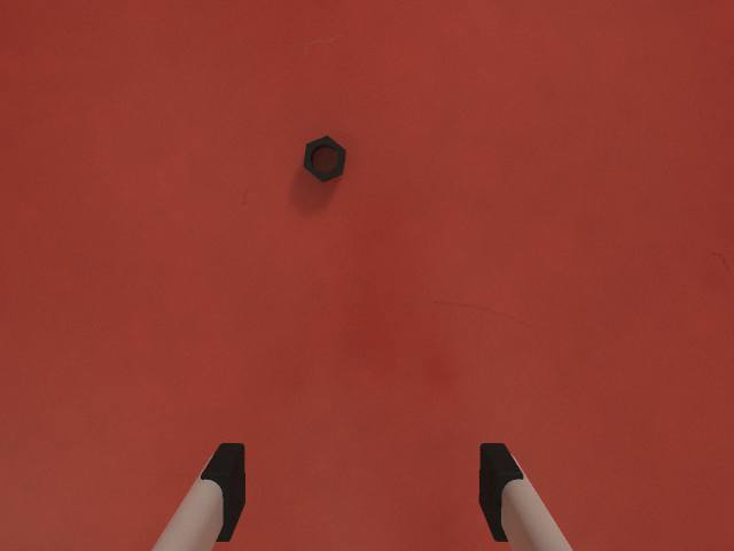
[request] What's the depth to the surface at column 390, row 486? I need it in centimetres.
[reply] Somewhere near 20.4 cm.
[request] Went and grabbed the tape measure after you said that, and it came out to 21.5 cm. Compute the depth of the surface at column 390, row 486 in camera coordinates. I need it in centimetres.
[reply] Depth: 21.5 cm.
